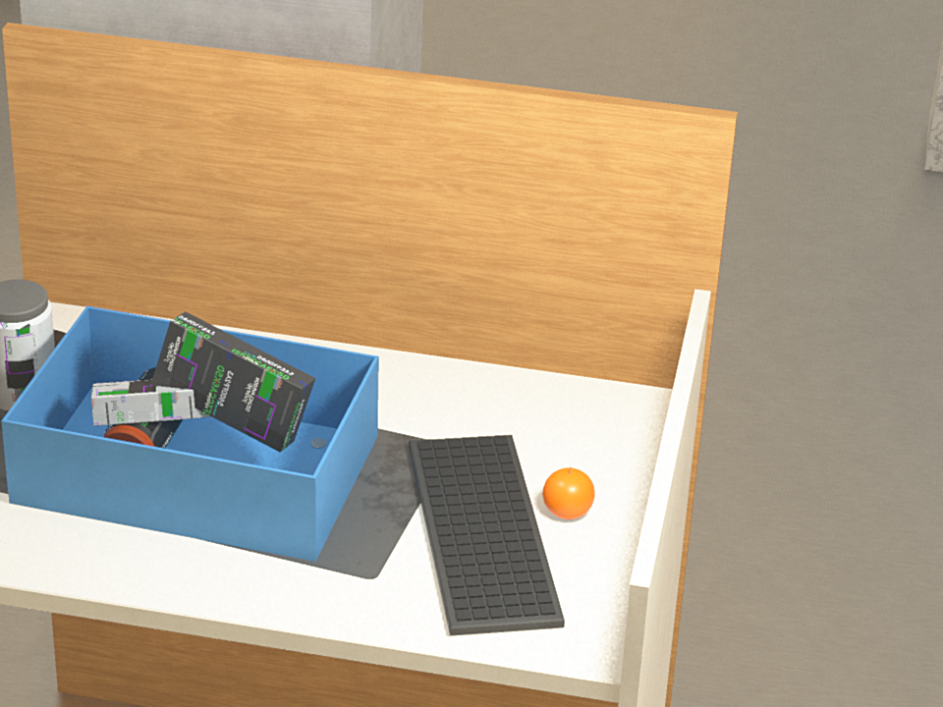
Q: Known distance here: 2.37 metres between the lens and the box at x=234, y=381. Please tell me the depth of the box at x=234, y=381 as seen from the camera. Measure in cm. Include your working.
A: Depth = 237.0 cm, as given
There's nothing to calculate: the depth is 237.0 cm.
